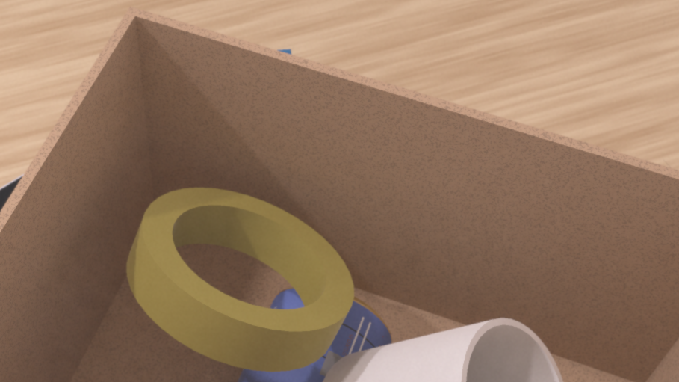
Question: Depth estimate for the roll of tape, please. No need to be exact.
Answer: 0.45 m.

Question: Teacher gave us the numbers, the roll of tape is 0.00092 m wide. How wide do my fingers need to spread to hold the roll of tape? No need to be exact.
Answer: Roughly 0.1 m. The 0.00092 m figure must have the wrong number or unit.

